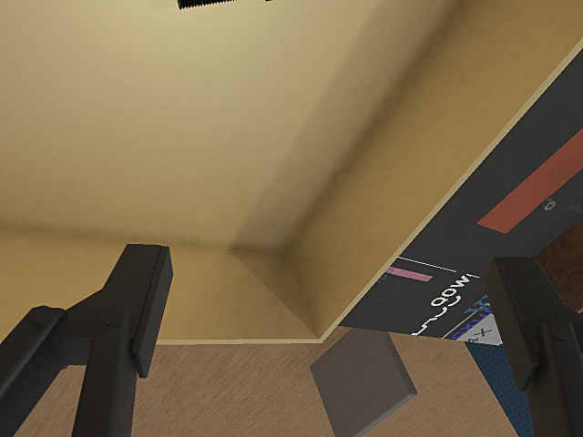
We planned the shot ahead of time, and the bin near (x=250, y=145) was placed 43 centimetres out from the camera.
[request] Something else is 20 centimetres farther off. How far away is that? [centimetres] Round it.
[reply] 63 centimetres
